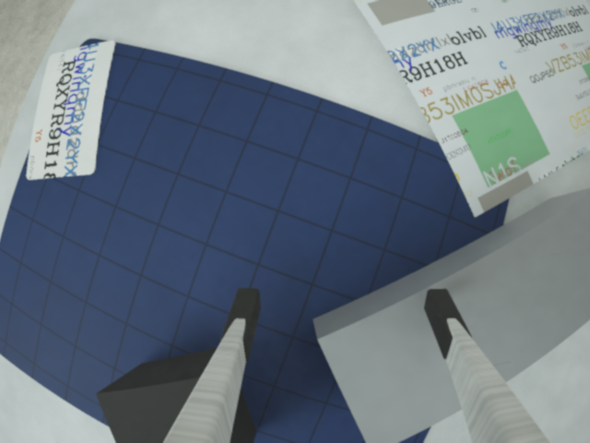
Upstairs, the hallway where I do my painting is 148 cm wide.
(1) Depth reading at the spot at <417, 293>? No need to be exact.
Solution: Roughly 13 cm.
